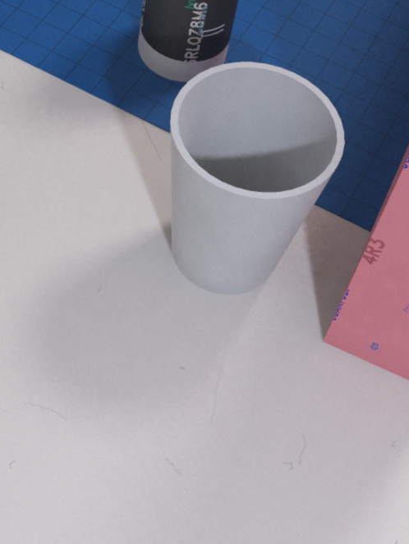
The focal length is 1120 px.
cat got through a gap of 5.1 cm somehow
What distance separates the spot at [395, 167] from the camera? 55.9 cm
